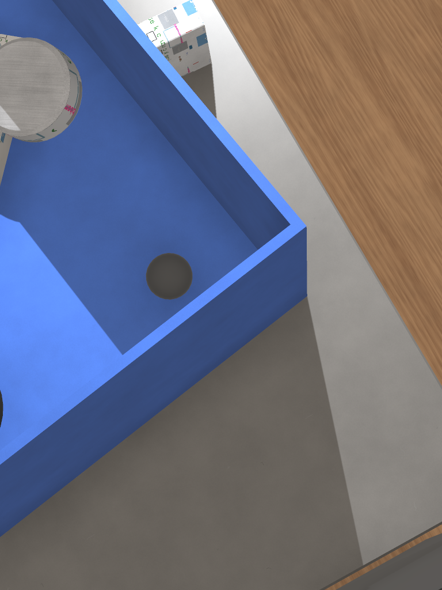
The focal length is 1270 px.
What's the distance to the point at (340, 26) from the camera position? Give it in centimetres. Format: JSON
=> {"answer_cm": 214}
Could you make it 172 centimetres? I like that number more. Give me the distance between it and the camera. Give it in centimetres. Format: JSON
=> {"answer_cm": 214}
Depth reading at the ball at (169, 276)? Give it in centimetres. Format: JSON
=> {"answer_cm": 107}
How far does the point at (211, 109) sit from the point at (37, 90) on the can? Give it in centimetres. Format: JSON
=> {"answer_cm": 16}
